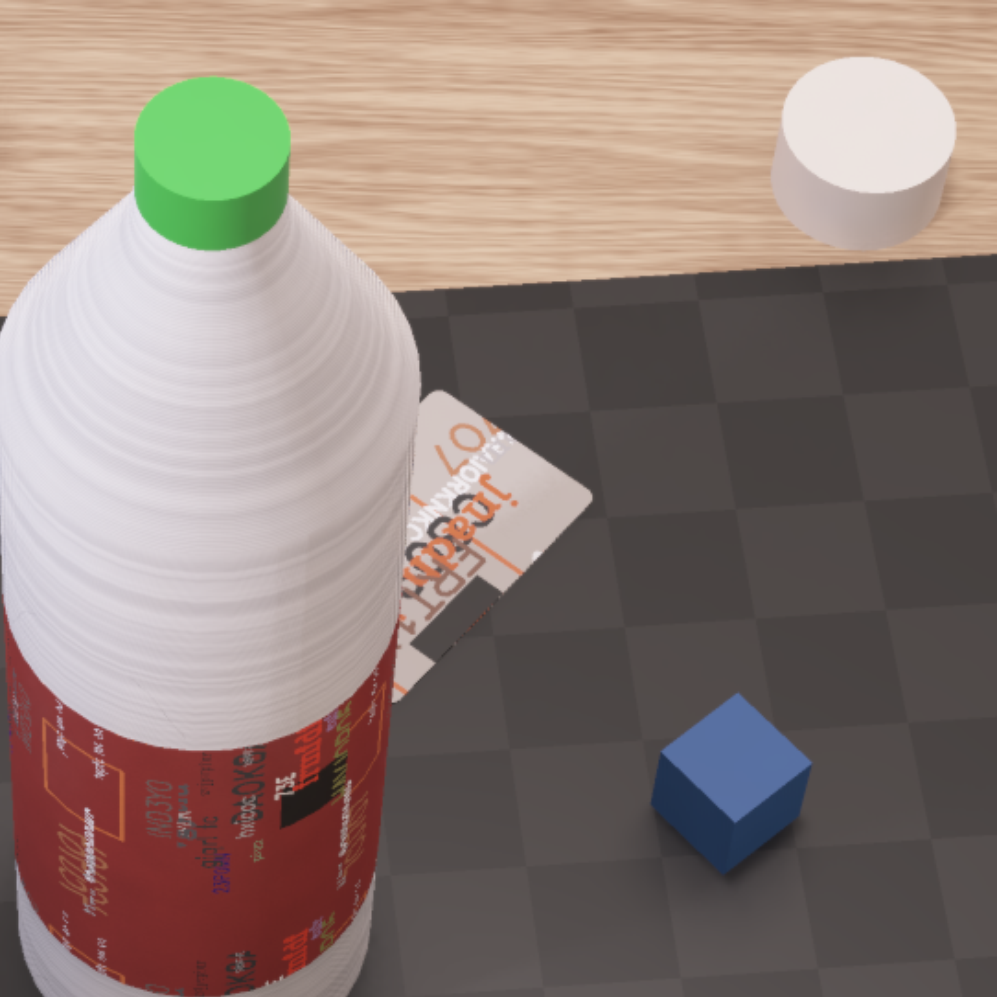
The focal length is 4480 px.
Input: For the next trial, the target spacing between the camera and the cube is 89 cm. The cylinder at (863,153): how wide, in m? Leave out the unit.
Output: 0.046
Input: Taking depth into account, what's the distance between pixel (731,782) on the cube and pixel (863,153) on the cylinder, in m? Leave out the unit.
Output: 0.204
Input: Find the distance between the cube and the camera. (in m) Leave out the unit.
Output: 1.107
